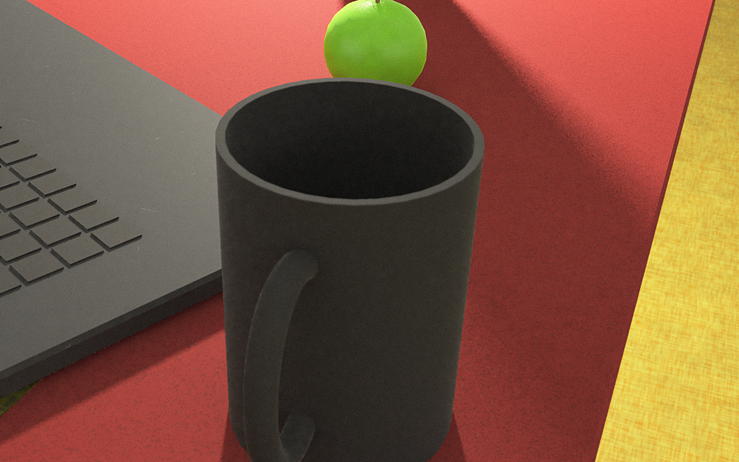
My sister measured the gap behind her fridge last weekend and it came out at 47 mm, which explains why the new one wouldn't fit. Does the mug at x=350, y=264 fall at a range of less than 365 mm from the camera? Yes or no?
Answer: Yes.
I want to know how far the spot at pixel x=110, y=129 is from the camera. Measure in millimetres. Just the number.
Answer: 511
